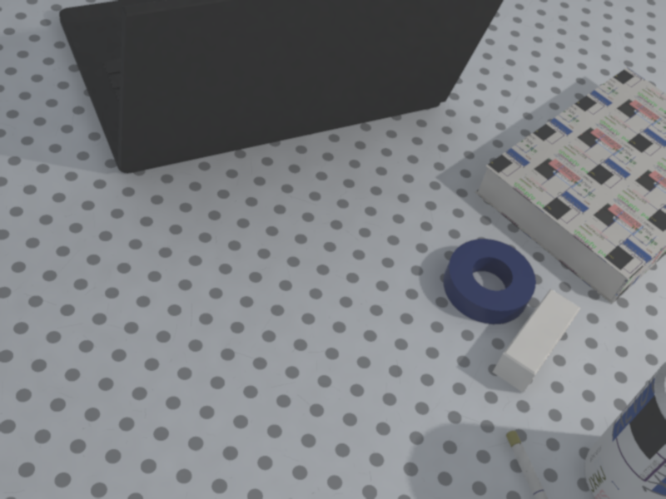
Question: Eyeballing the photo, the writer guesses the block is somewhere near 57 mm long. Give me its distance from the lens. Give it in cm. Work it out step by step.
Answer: True span ≈ 7.9 cm
Endpoints: (507, 382), (564, 298)
Apparent span = √((564 - 507)² + (382 - 298)²) = 102 px
Focal length ≈ 890 px
Distance from the camera = focal length · true span / apparent span = 890 · 7.9 / 102 = 68.9 cm
